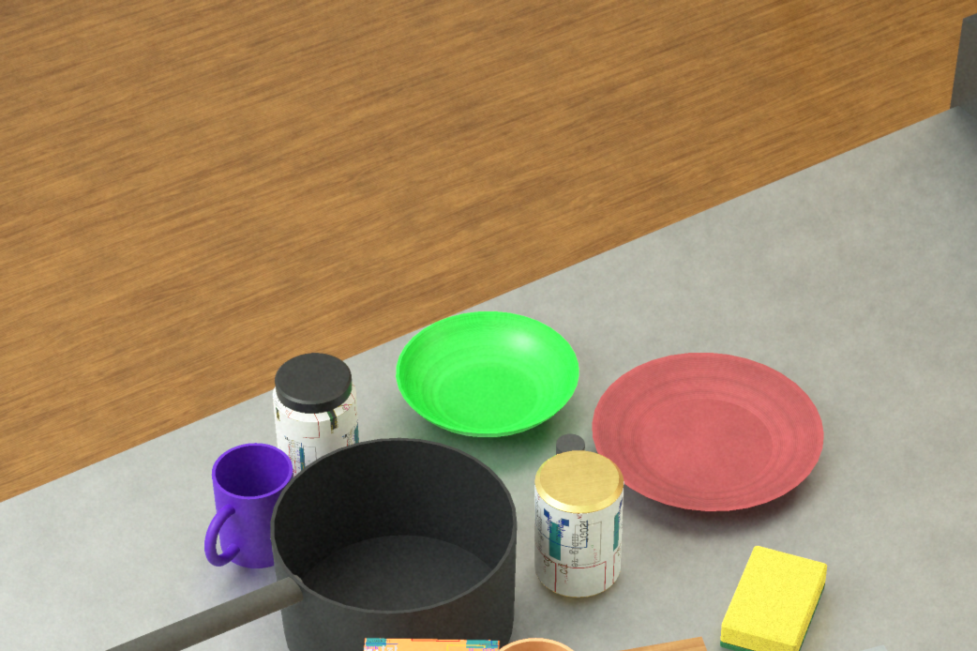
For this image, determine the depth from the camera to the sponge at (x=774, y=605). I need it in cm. About 200 centimeters.
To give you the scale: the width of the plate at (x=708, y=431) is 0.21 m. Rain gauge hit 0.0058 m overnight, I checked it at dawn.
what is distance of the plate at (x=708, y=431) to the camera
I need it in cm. About 222 centimeters.
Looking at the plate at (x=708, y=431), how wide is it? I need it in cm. 21 centimeters.
